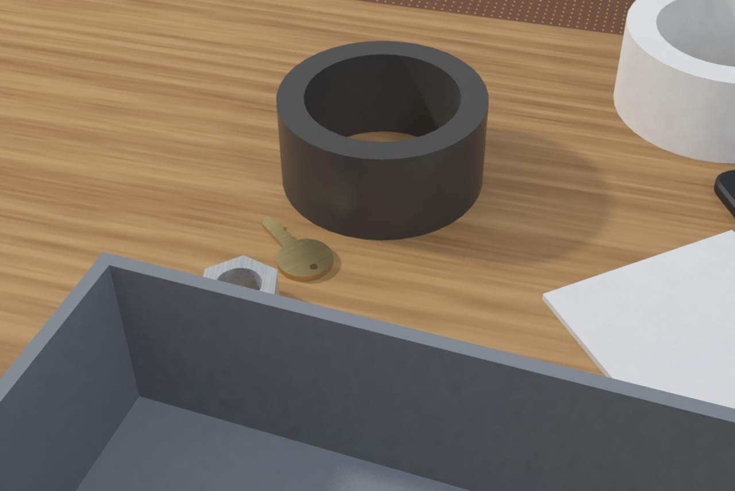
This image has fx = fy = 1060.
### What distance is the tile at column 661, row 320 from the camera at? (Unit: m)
0.458 meters

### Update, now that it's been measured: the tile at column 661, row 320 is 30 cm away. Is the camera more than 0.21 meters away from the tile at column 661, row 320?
yep

